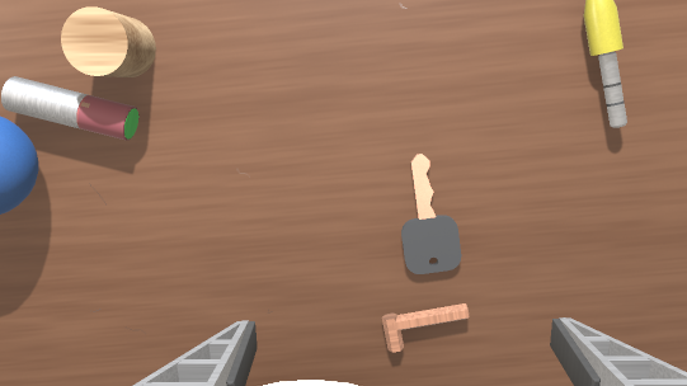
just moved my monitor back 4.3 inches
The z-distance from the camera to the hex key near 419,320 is 9.3 inches.
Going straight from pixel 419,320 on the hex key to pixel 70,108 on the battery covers 6.6 inches.
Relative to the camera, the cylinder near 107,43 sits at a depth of 7.8 inches.
